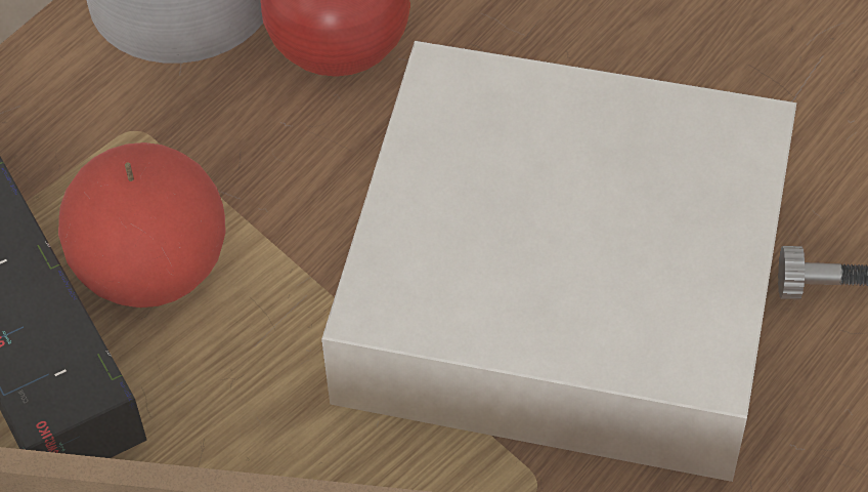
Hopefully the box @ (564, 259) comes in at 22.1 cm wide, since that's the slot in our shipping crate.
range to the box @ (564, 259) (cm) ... 81.6
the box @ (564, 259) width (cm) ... 17.7
